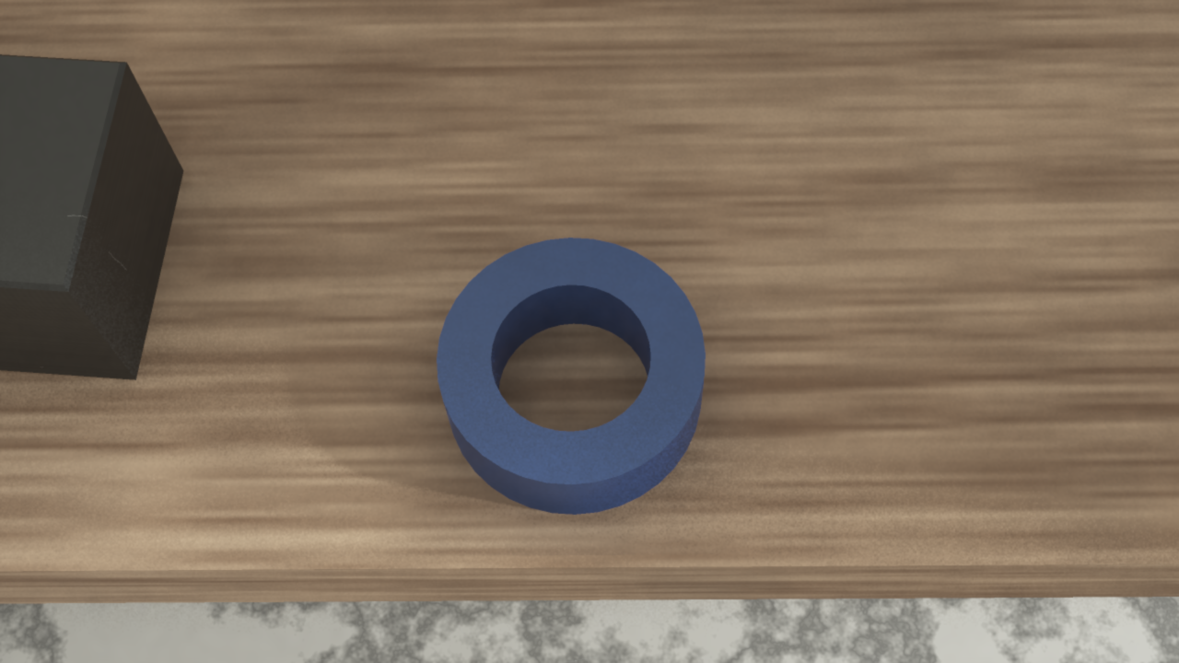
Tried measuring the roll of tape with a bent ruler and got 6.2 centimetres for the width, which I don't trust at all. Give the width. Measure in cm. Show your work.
Depth ≈ 30.2 cm
Edges: (446, 409), (702, 341)
Apparent size = sqrt((702 - 446)^2 + (409 - 341)^2) = 265 px
Focal length ≈ 1520 px
Real size = depth * apparent size / focal length = 30.2 * 265 / 1520 = 5.3 cm
